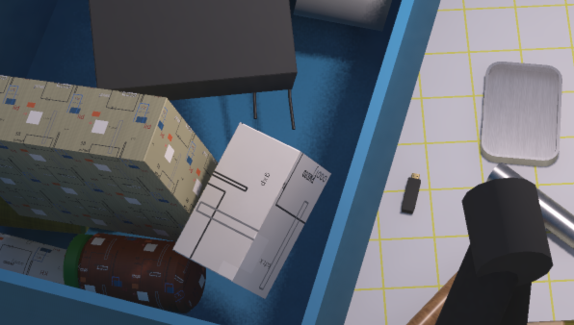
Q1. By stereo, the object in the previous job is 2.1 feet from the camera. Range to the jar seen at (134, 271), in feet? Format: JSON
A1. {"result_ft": 6}

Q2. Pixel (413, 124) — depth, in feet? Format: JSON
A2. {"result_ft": 6.8}

